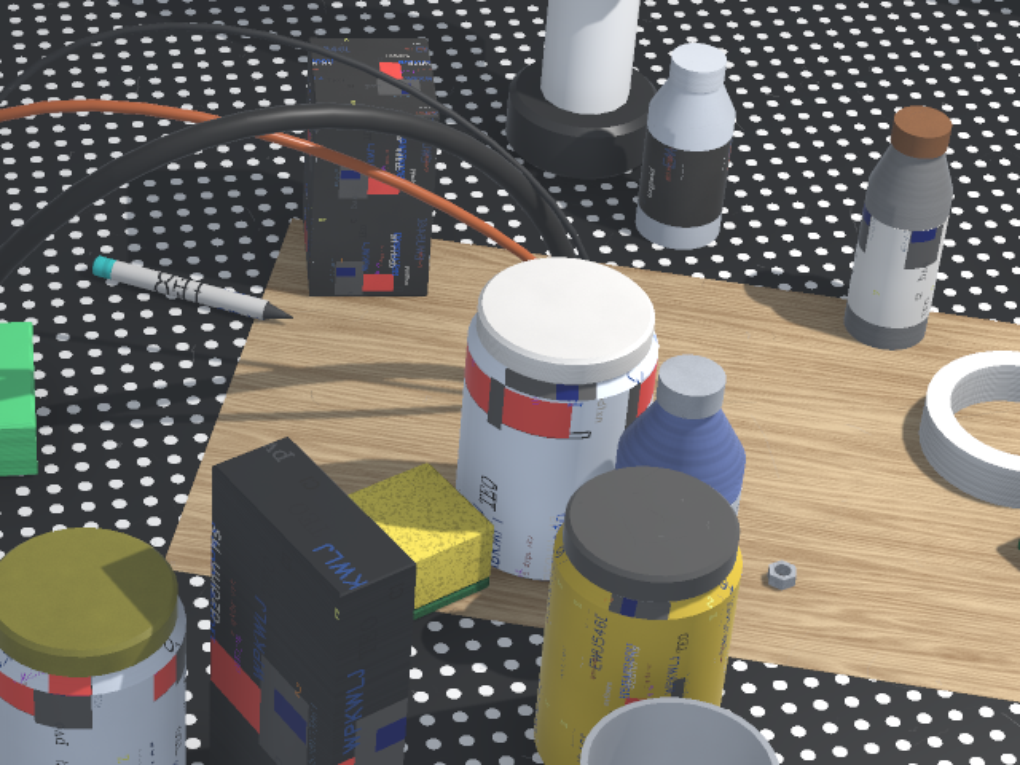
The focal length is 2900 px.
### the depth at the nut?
About 4.6 ft.

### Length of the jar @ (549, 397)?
About 0.5 ft.

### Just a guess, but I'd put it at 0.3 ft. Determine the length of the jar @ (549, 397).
About 0.5 ft.

